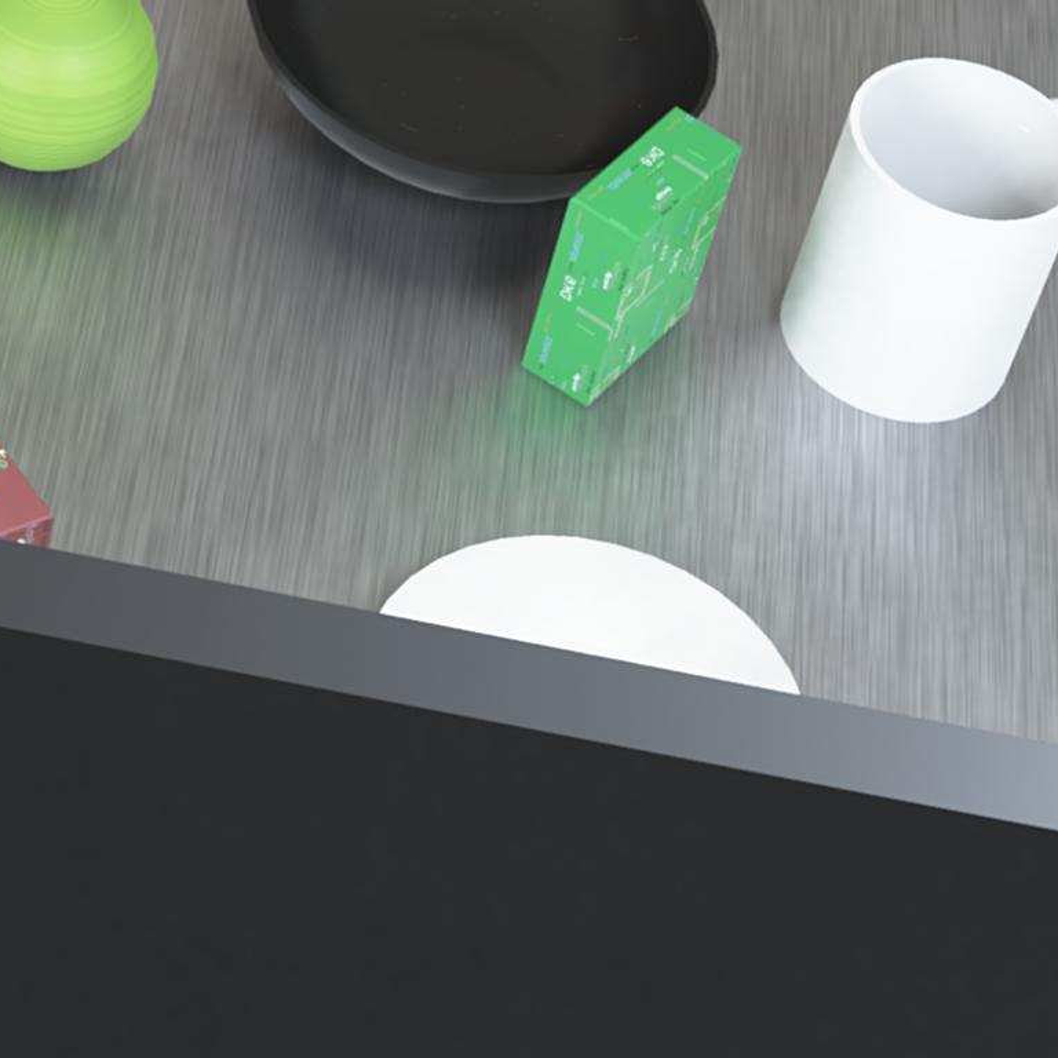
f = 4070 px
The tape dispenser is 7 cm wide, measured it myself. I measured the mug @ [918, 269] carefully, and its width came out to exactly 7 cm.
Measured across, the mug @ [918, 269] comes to 7 cm.
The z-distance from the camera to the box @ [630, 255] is 114 cm.
